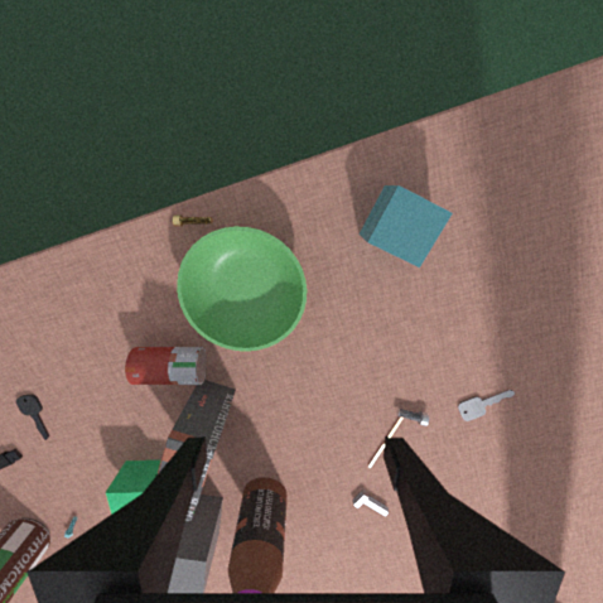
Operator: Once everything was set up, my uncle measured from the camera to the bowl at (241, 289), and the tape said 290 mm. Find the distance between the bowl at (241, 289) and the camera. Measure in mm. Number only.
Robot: 290
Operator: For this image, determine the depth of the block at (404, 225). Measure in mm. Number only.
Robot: 234
